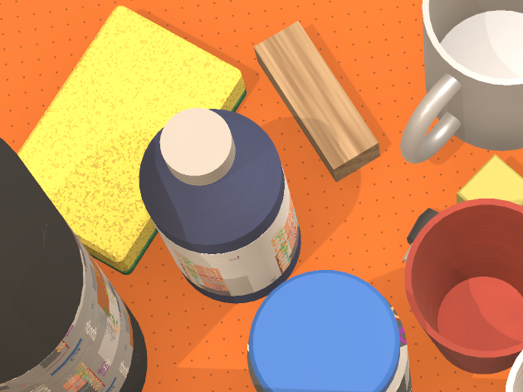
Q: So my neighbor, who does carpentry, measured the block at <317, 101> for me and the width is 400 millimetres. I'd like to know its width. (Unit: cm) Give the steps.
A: 400 millimetres can't be right, so I'll go by the picture.
Distance ≈ 87.6 cm
Endpoints: (293, 116), (340, 85)
Apparent span = √((340 - 293)² + (116 - 85)²) = 56 px
Focal length ≈ 1770 px
Actual span = distance · apparent span / focal length = 87.6 · 56 / 1770 = 2.8 cm
